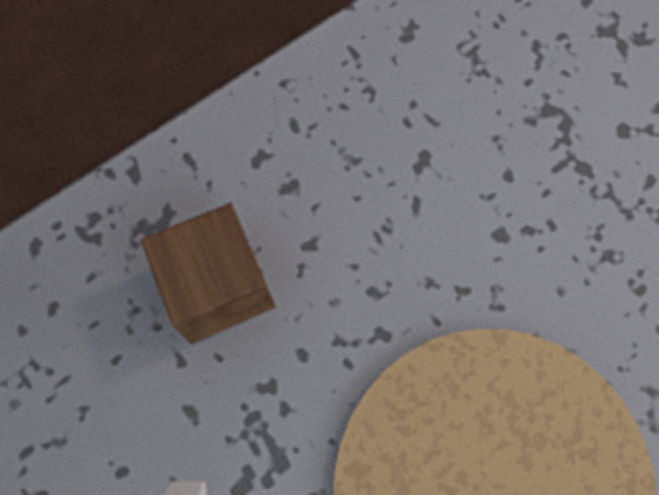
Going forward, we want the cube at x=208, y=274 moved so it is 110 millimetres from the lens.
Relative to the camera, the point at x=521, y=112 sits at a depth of 264 millimetres.
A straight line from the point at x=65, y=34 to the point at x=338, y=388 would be 608 millimetres long.
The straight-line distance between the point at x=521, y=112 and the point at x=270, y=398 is 124 millimetres.
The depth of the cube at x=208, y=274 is 223 millimetres.
